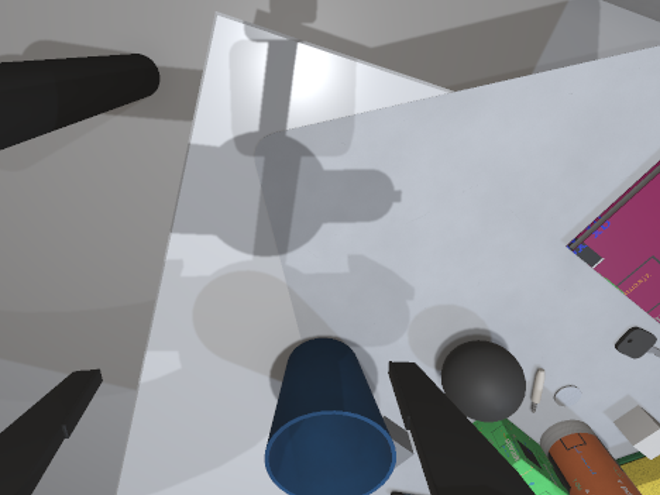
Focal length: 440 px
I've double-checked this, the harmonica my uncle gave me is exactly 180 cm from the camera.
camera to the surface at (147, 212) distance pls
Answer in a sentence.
The depth is 105.4 cm.

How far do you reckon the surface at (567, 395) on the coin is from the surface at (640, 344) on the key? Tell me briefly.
Just about 7.4 cm.

